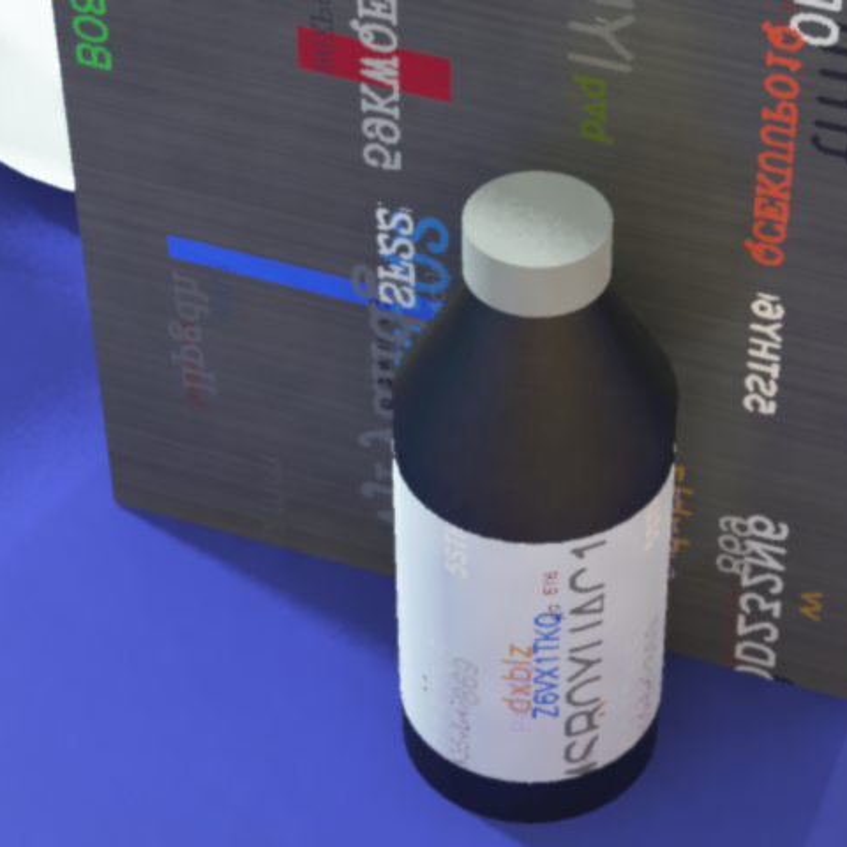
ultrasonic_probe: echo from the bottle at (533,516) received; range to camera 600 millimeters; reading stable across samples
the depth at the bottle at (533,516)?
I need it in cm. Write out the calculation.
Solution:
Distance from the camera = 60.0 cm (as stated)
No estimate is needed, so the answer is 60.0 cm.
